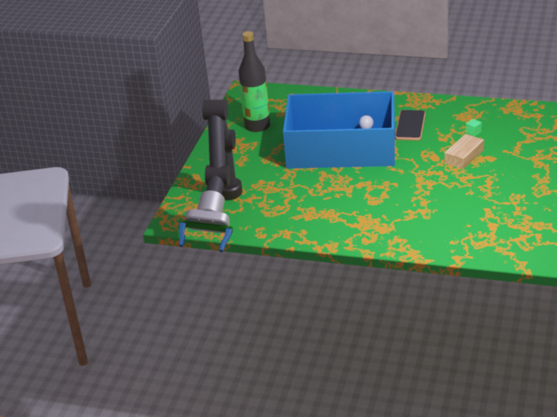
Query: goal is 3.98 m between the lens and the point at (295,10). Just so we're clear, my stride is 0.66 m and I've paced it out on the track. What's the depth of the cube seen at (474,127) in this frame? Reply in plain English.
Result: Close to 3.34 m.
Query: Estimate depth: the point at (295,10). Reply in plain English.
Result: It's roughly 5.05 m from the lens.
